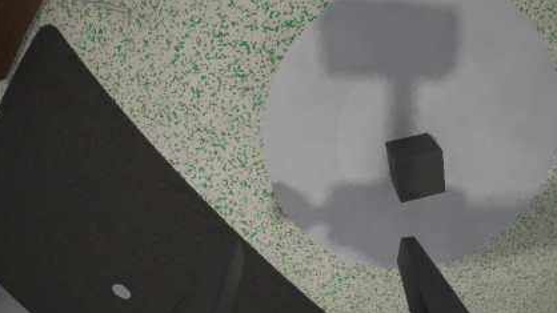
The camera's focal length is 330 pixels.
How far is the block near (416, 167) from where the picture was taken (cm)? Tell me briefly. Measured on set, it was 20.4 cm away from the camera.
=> That's 20.4 cm.
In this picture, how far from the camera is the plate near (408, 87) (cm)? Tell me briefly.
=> It's 21.5 cm away.
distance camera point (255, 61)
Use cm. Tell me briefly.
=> 22.3 cm from the camera.
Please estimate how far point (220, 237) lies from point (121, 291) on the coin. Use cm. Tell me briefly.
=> 16.2 cm
